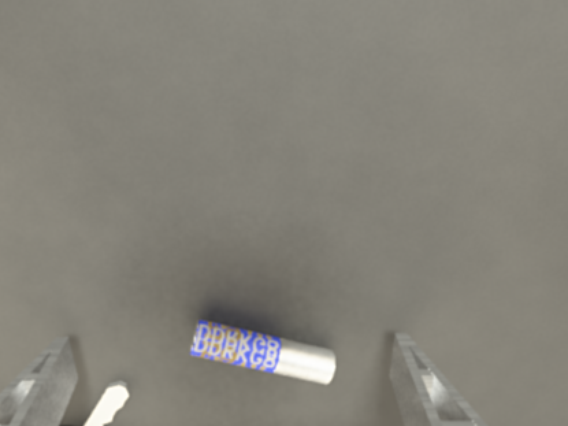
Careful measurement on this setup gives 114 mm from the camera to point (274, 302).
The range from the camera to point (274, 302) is 114 mm.
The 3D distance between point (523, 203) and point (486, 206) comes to 8 mm.
